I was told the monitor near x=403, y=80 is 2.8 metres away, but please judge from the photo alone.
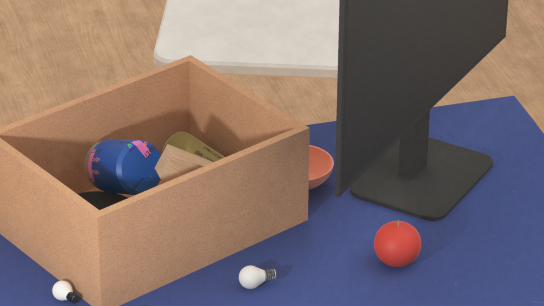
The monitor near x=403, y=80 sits 3.1 metres from the camera.
